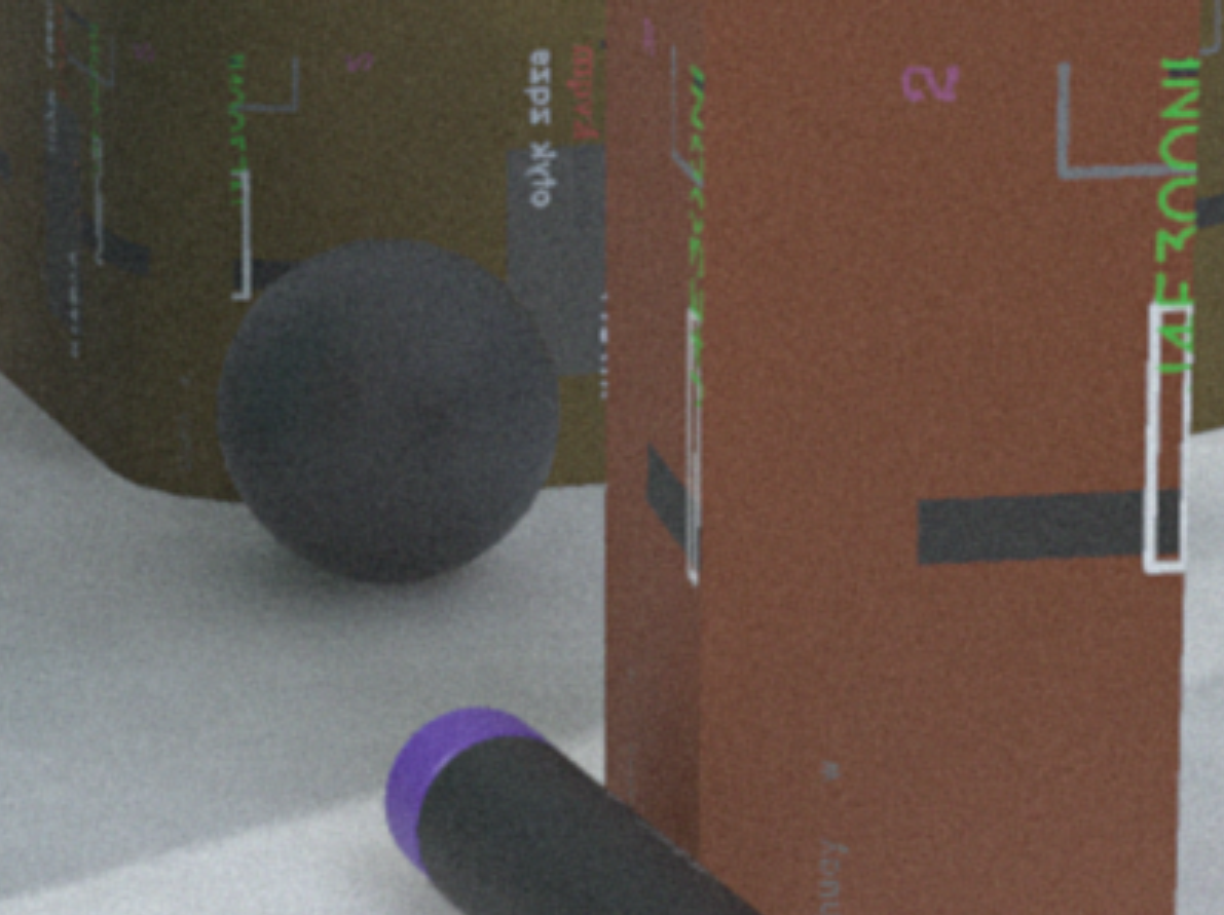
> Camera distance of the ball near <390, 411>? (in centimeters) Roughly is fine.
68 centimetres
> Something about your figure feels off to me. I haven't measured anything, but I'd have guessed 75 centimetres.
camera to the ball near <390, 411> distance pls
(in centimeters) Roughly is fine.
68 centimetres
